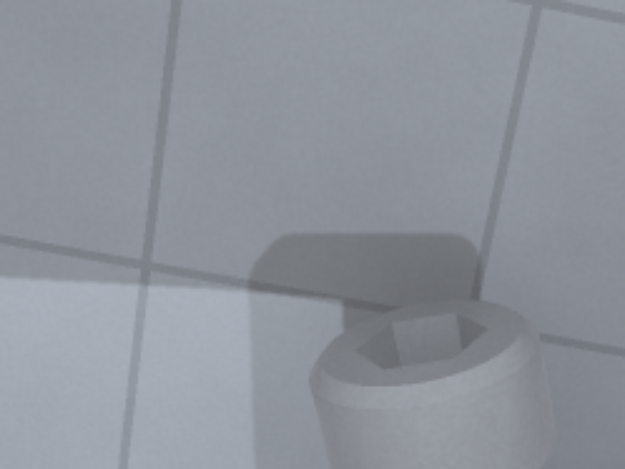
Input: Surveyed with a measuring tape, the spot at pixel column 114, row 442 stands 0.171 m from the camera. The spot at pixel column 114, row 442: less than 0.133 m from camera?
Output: No
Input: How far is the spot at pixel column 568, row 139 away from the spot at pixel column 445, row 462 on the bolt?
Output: 0.049 m
